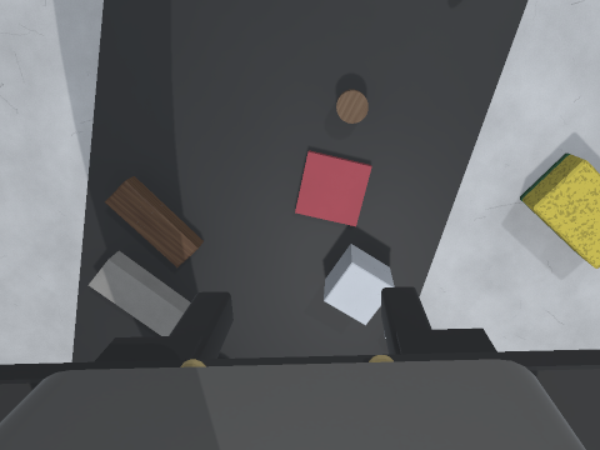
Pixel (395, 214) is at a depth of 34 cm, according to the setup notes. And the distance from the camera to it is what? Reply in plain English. 34 cm from the camera.
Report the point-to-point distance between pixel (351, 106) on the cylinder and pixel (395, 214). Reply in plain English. It comes to 8.9 cm.
